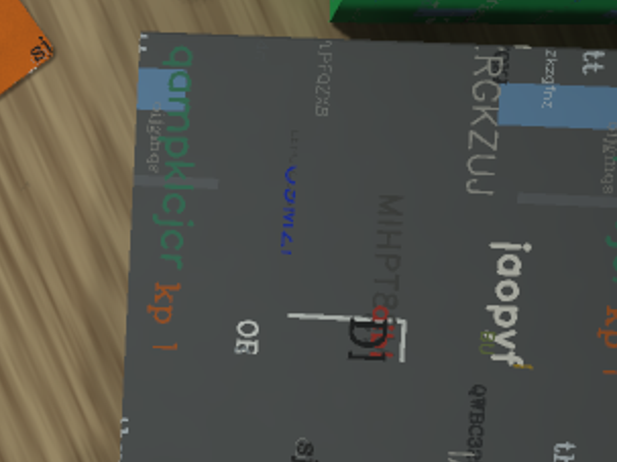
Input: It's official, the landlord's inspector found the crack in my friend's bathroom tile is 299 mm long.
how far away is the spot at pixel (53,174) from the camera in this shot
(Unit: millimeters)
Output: ~208 mm
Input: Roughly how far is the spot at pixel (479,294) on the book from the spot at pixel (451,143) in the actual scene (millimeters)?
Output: ~45 mm
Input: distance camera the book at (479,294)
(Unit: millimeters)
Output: ~208 mm
